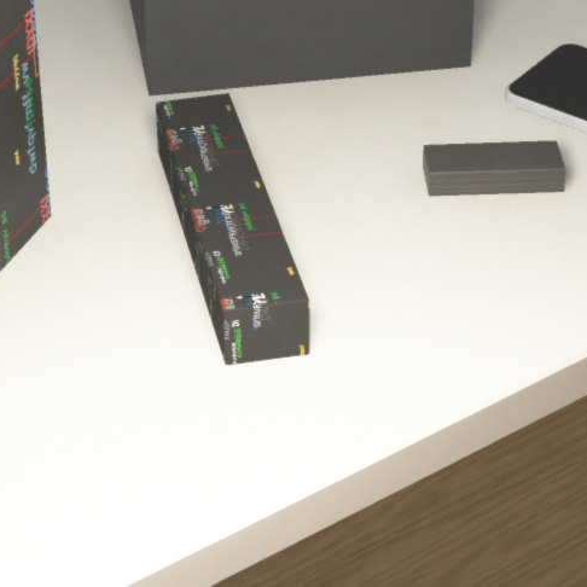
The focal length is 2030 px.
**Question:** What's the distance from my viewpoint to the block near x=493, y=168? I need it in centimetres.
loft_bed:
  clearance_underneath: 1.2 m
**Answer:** 112.7 centimeters.

